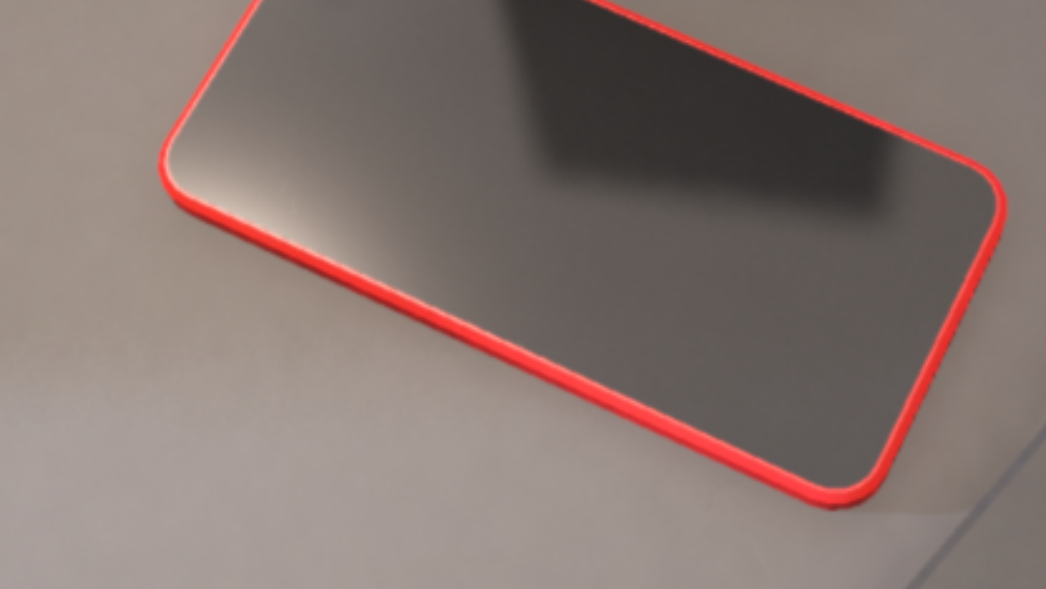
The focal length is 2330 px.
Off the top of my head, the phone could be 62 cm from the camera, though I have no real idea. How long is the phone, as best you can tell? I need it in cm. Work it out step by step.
Distance from the camera ≈ 42.9 cm
Edges: (238, 27), (942, 356)
Apparent size = √((942 − 238)² + (356 − 27)²) = 777 px
Actual size = distance from the camera × apparent size ÷ focal length = 42.9 × 777 ÷ 2330 = 14.3 cm
